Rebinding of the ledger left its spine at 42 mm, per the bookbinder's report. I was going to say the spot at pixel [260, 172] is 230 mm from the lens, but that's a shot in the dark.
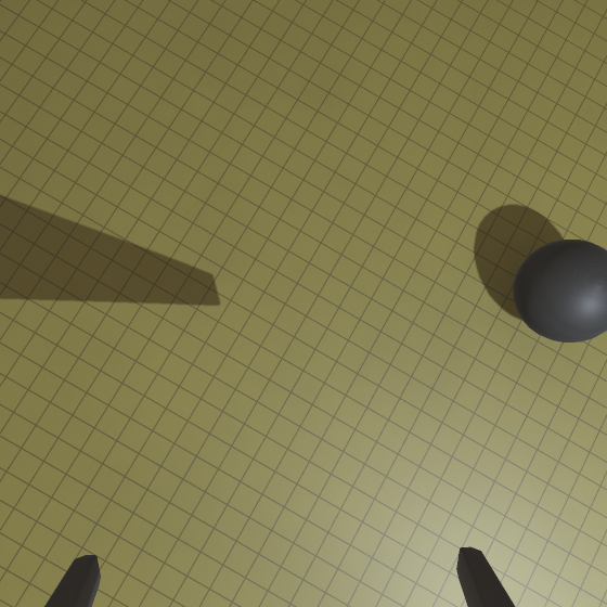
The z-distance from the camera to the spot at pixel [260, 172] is 245 mm.
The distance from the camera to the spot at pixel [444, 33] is 260 mm.
